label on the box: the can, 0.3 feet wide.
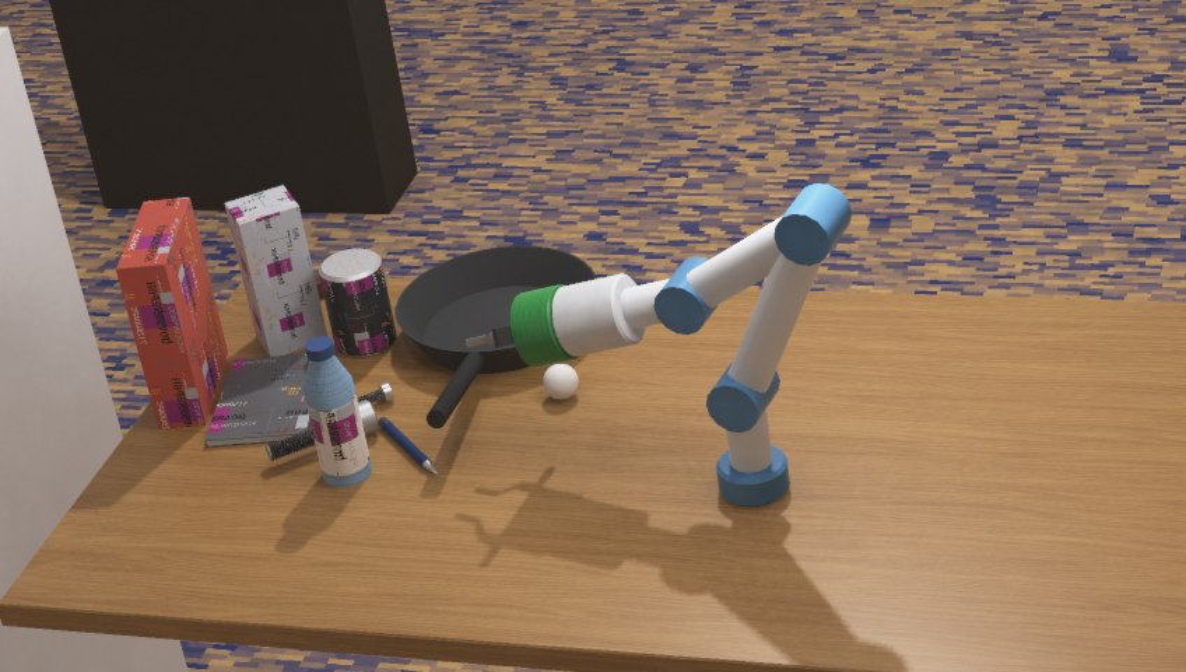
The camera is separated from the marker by 11.3 feet.
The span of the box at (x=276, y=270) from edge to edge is 0.3 feet.
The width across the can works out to 0.3 feet.
